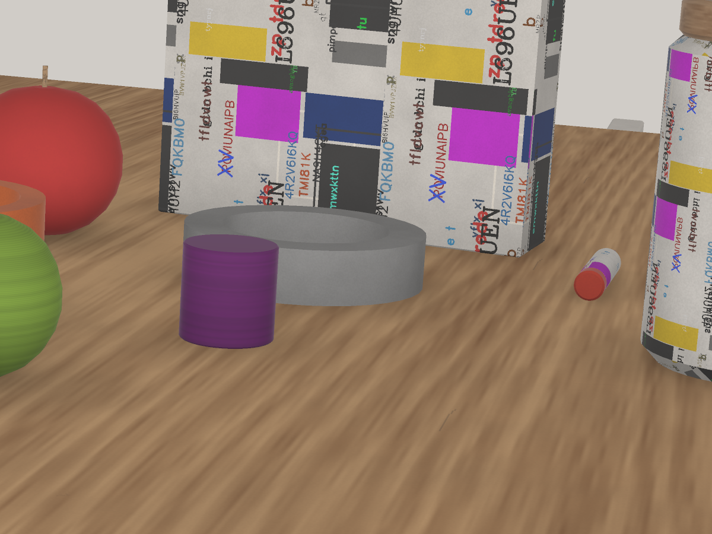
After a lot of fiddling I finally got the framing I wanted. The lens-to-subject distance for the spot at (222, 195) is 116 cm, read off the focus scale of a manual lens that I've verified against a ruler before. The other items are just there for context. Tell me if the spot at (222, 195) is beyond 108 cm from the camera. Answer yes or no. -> yes
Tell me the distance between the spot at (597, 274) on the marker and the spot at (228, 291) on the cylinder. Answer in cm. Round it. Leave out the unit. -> 23
